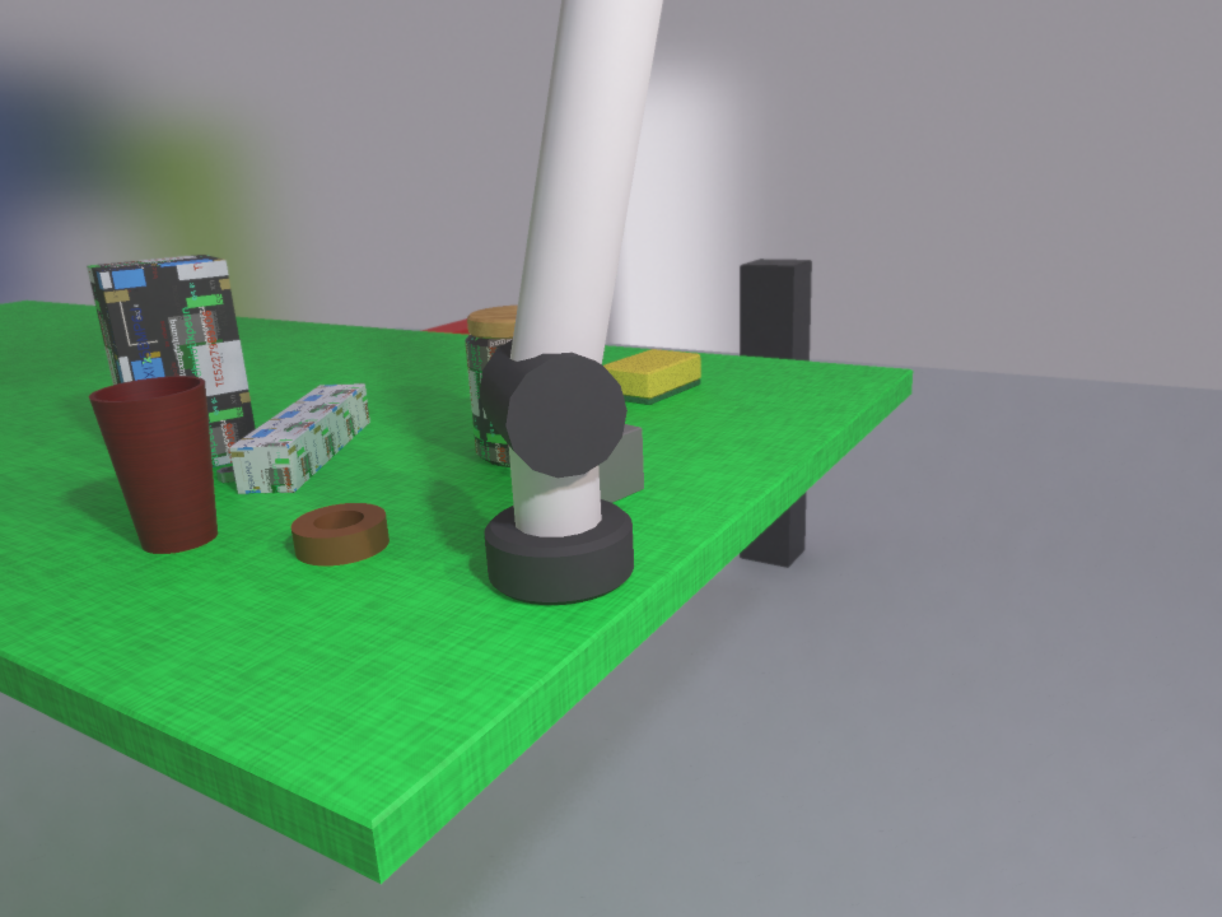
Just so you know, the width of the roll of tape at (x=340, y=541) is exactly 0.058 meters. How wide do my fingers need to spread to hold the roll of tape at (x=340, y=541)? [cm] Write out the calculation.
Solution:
Physical size = 5.8 cm (given)
There's nothing to calculate: the width is 5.8 cm.
